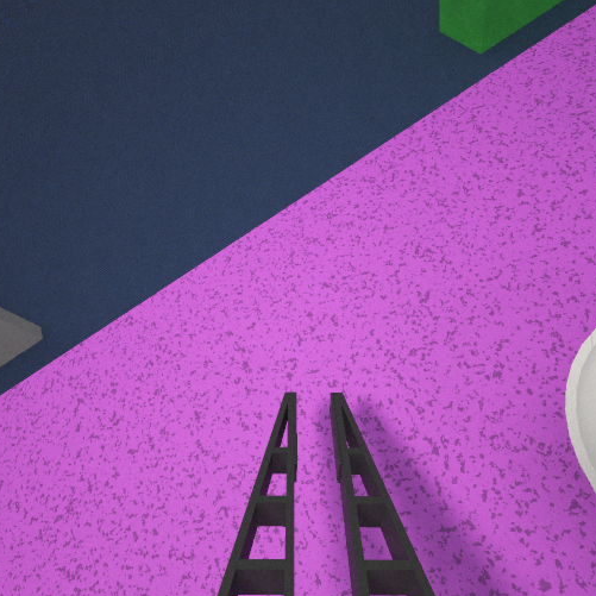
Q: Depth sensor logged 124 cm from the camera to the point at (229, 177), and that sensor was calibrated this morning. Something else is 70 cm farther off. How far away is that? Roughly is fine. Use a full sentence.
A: That would be 194 cm.
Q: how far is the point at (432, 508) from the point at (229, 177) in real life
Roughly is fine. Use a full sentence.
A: The direct distance between the point at (229, 177) and the point at (432, 508) works out to 120 cm.
